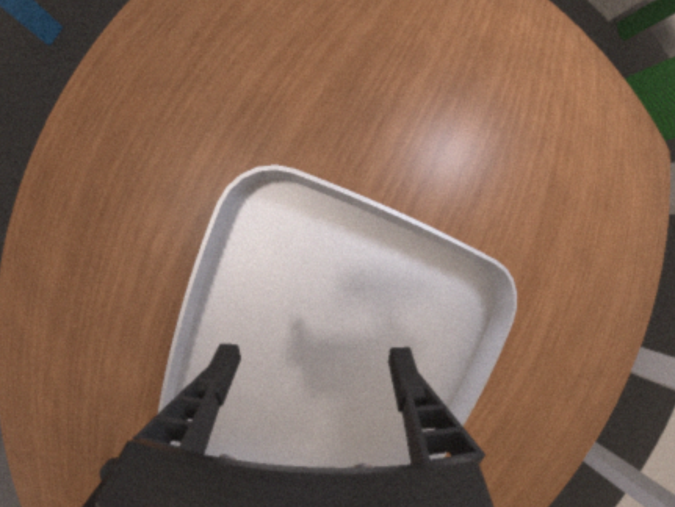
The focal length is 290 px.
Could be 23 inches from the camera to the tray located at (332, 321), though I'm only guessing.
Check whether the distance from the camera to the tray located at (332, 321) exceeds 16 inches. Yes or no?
no
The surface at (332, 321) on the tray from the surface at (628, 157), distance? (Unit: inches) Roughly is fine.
22 inches
